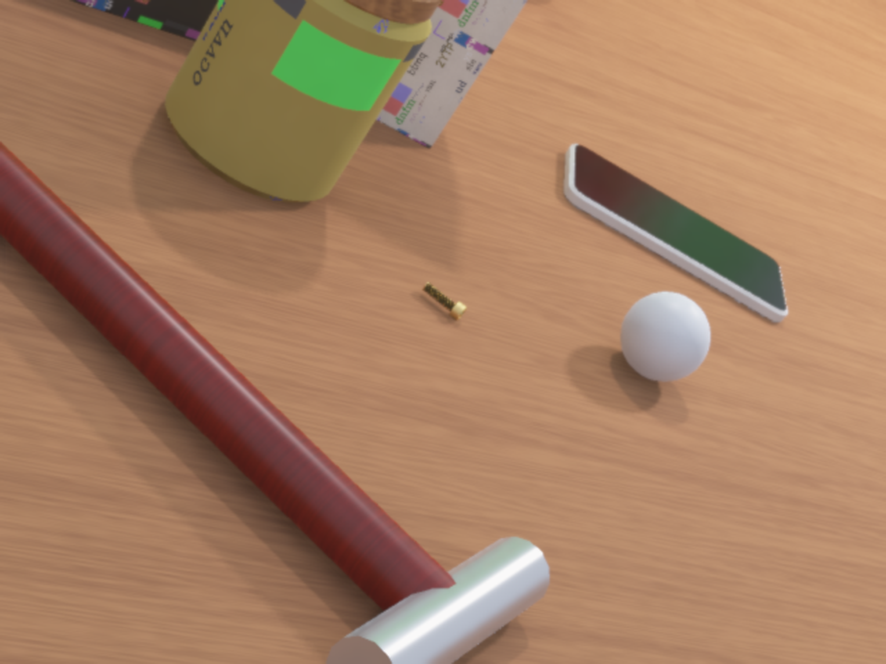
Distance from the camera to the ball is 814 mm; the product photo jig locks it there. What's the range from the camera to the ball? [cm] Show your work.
Depth ≈ 81.4 cm (as stated)
So the depth is 81.4 cm.
